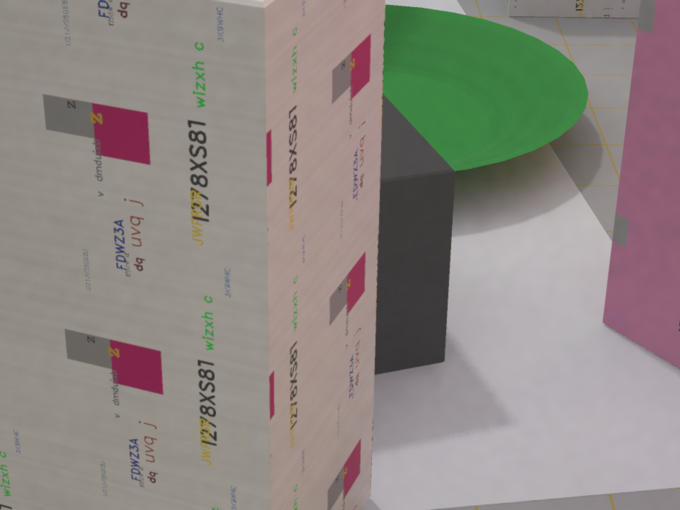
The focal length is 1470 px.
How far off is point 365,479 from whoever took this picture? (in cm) 38.3 centimetres.
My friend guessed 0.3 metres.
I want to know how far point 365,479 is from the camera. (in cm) 38.3 centimetres.
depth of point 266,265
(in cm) 28.7 centimetres.
